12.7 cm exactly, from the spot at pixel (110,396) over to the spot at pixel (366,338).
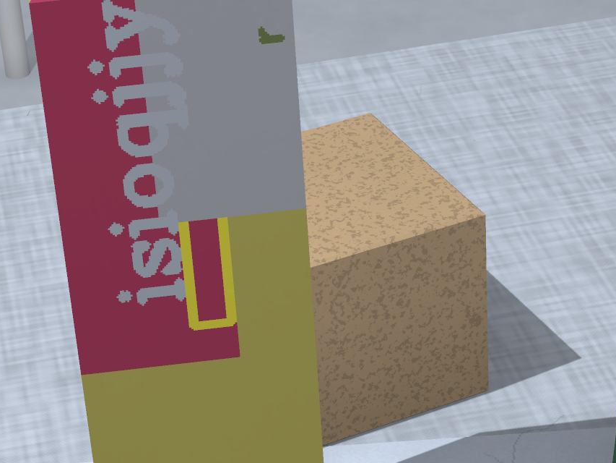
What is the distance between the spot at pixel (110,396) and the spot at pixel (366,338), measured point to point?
12.7 cm
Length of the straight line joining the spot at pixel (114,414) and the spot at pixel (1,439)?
~14.2 cm
